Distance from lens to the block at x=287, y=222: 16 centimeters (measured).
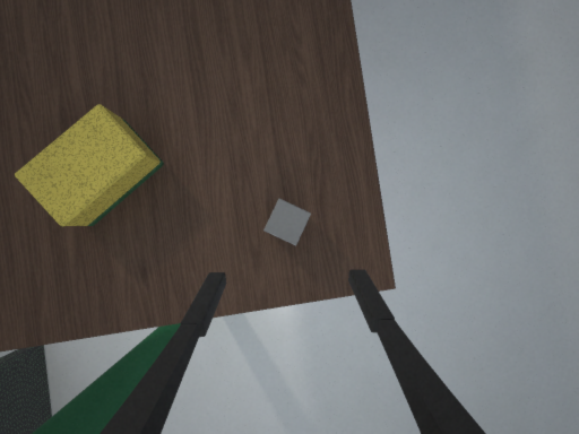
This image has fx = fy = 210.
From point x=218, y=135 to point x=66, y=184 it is 12 centimeters.
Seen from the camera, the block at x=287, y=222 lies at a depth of 16 centimeters.
